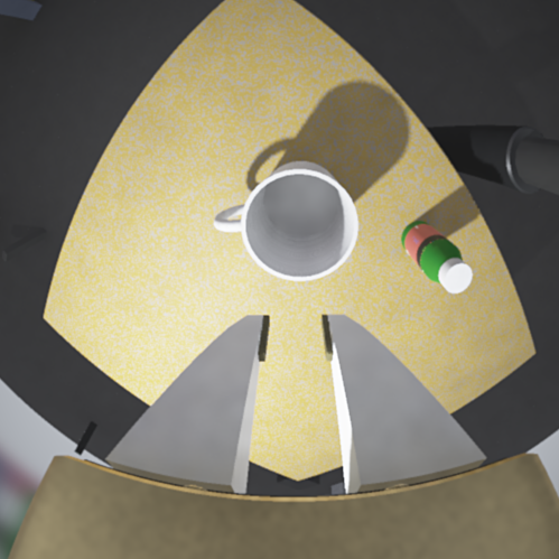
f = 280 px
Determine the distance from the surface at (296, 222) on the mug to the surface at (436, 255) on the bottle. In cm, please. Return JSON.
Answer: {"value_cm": 15.9}
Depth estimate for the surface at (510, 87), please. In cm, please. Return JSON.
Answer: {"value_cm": 72.9}
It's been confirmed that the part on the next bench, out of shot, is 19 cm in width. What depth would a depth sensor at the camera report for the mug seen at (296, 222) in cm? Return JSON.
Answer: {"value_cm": 31.7}
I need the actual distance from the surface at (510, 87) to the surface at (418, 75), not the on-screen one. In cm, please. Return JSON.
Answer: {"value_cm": 48.9}
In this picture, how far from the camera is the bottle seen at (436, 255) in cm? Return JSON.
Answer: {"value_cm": 23.5}
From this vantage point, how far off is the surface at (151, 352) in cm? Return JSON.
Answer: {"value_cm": 44.5}
